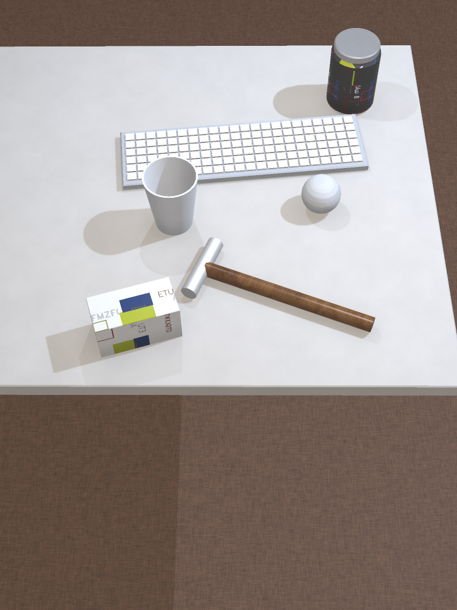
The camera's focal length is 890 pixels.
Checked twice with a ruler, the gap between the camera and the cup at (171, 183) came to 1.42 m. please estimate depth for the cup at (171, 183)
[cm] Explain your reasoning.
Distance = 142.0 cm (as stated)
Answer: 142.0 cm
